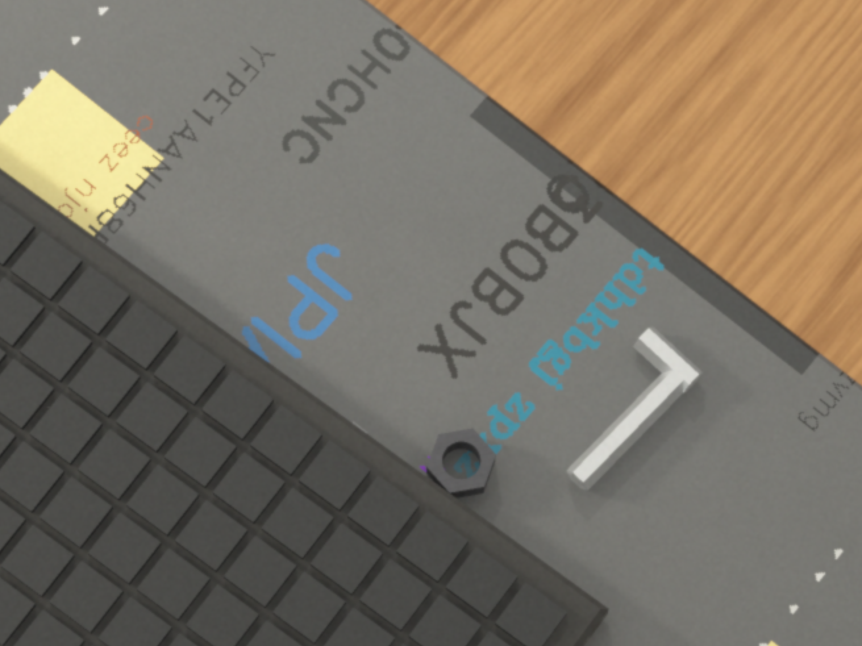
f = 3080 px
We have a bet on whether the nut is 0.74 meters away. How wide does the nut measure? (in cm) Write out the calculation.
Distance ≈ 97.0 cm
Opposite edges: (433, 451), (490, 472)
Apparent size = √((490 − 433)² + (472 − 451)²) = 61 px
Actual size = distance × apparent size ÷ focal length = 97.0 × 61 ÷ 3080 = 1.9 cm
